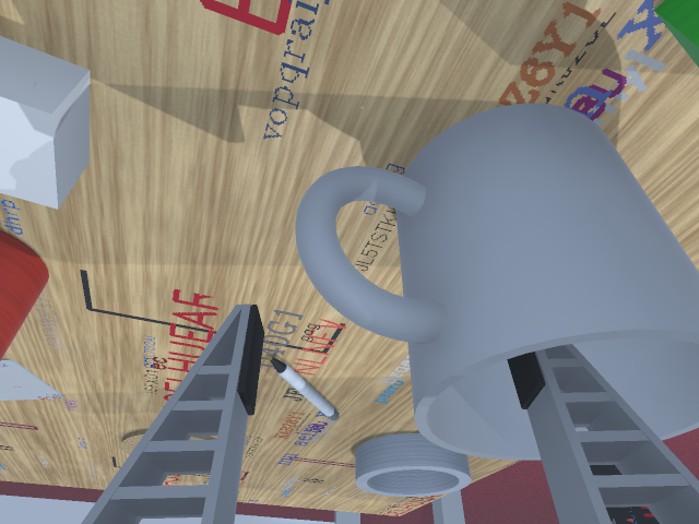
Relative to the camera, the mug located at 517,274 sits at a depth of 9 centimeters.
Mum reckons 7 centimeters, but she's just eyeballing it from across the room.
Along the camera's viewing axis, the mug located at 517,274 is 9 centimeters out.
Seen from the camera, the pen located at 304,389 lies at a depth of 27 centimeters.
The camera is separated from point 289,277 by 19 centimeters.
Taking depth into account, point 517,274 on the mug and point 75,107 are 12 centimeters apart.
